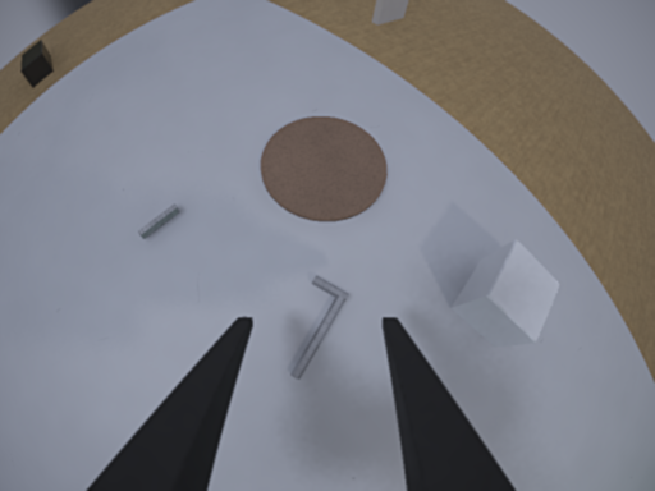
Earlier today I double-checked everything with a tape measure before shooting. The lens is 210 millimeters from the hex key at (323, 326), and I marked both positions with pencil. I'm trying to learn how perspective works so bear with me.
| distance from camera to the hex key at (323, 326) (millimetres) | 210 |
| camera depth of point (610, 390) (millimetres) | 208 |
